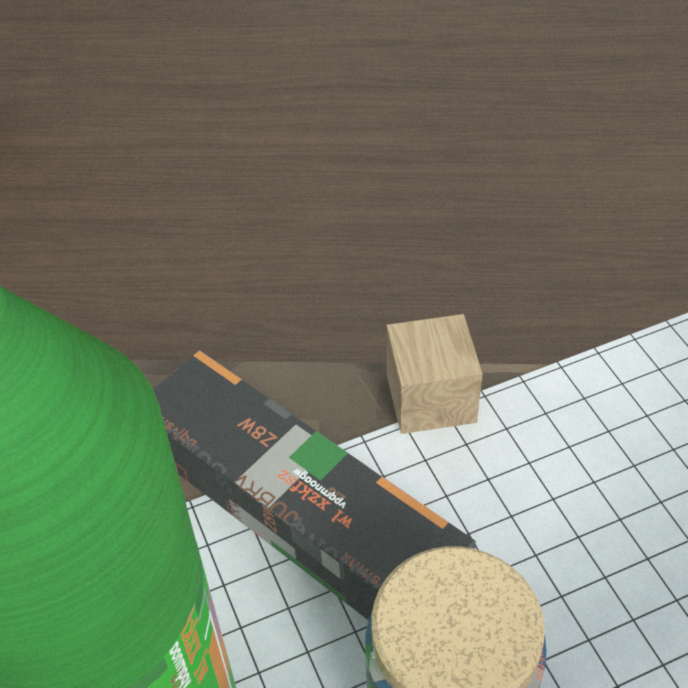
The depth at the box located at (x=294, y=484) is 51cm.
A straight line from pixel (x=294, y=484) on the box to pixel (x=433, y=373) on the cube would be 9cm long.
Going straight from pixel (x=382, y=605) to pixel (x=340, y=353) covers 133cm.
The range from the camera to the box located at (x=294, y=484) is 51cm.
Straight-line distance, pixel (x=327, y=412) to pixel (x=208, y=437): 8cm.
